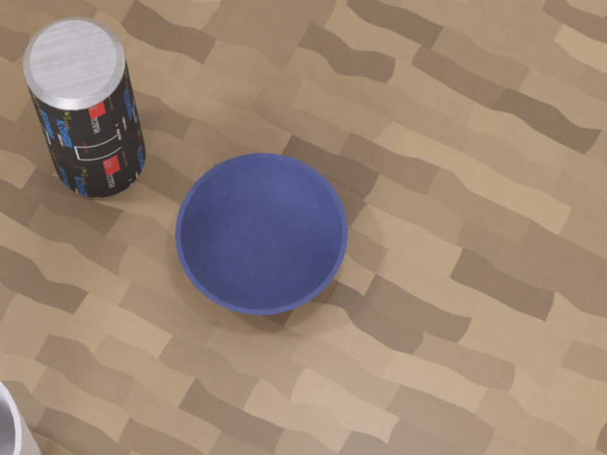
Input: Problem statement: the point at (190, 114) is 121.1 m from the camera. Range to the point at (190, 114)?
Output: About 121.1 cm, going by the photo. Is 121.1 m a typo?
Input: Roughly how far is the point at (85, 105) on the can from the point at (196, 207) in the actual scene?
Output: Roughly 12.2 cm in a straight line.
